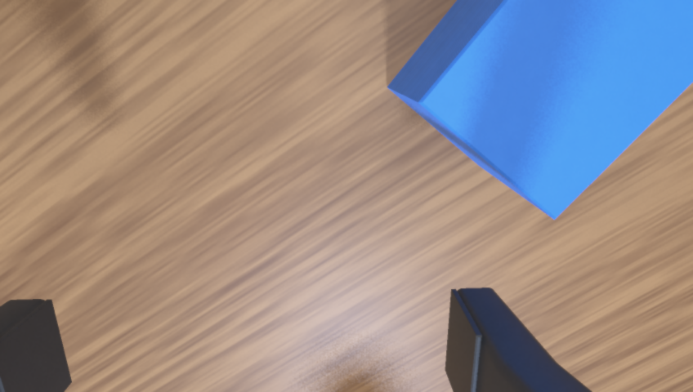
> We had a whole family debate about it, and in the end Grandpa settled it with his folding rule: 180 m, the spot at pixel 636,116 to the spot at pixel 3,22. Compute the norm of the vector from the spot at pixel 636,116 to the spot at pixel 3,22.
I think there's been a mix-up: it looks like 180 mm, not 180 m.
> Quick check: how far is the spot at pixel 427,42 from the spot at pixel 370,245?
75 mm
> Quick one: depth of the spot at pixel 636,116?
92 mm
